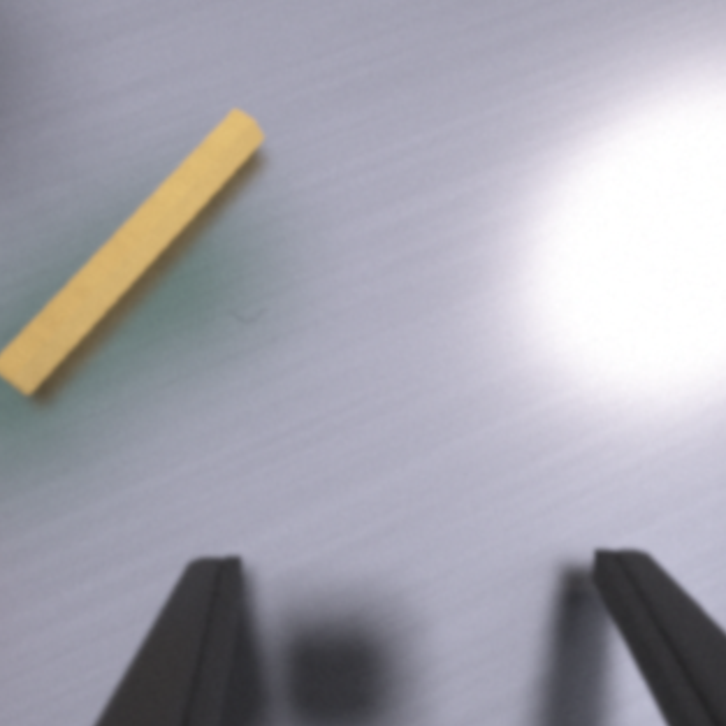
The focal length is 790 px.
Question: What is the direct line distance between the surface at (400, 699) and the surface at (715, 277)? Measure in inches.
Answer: 3.3

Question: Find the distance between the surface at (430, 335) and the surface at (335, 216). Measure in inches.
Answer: 1

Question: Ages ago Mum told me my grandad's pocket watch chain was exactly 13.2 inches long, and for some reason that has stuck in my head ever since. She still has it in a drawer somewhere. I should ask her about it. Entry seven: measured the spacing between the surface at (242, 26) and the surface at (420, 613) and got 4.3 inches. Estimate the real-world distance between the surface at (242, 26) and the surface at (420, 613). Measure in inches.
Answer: 4.3

